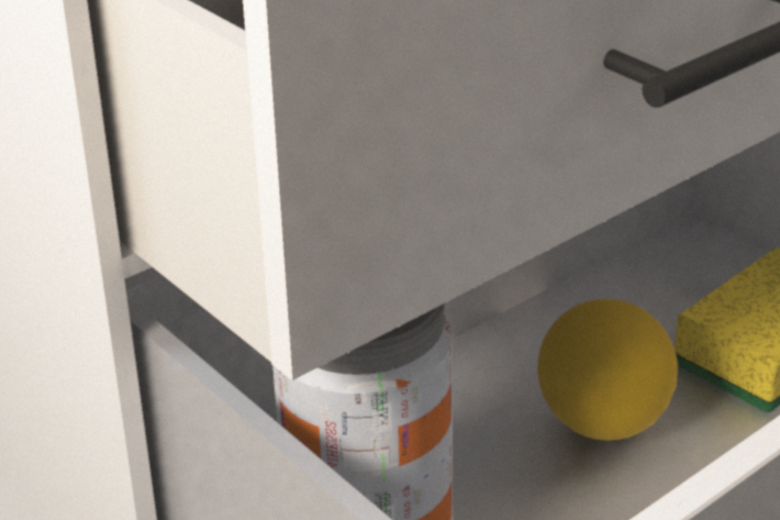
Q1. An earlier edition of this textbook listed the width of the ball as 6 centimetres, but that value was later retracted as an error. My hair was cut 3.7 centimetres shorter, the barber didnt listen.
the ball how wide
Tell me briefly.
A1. Approximately 6.5 centimetres.

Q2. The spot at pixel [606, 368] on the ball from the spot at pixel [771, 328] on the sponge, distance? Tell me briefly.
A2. Close to 11.1 centimetres.

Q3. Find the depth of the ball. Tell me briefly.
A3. Approximately 64.8 centimetres.

